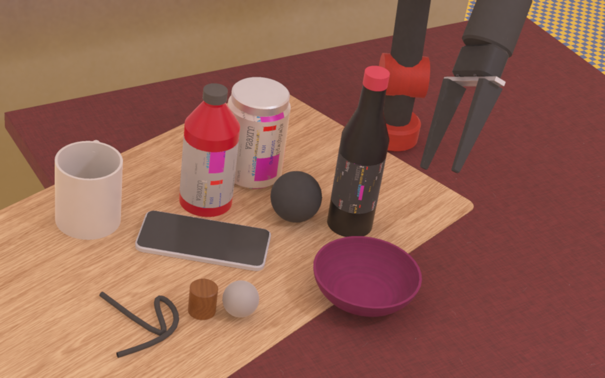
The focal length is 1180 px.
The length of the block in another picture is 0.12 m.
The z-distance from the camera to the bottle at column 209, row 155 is 1.46 m.
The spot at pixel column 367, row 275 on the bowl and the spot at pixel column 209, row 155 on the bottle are 0.24 m apart.
